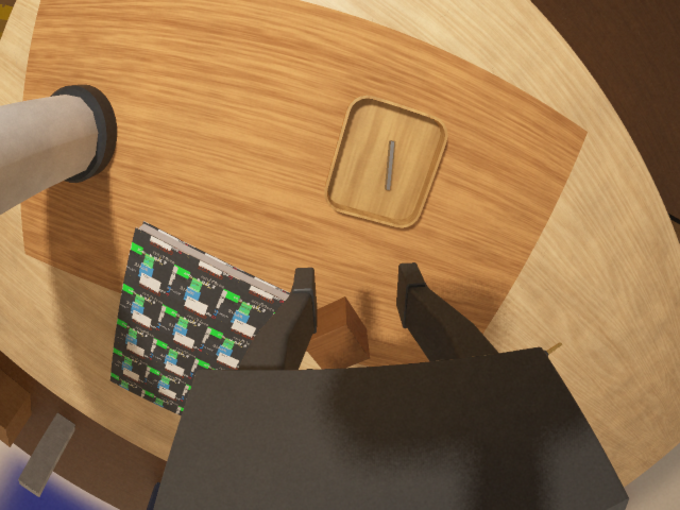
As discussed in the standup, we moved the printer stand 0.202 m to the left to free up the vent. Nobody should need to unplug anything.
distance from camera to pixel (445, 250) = 0.306 m
